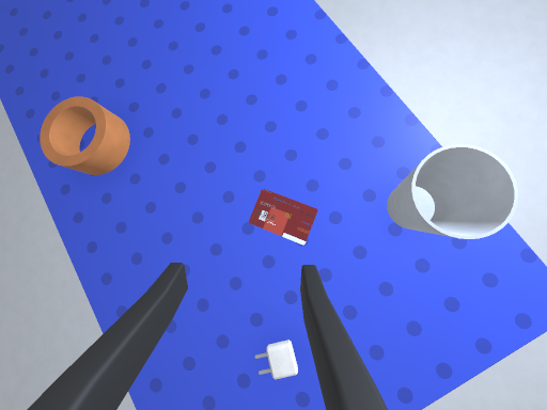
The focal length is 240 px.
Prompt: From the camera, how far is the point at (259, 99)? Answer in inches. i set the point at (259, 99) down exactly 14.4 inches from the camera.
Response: 14.4 inches

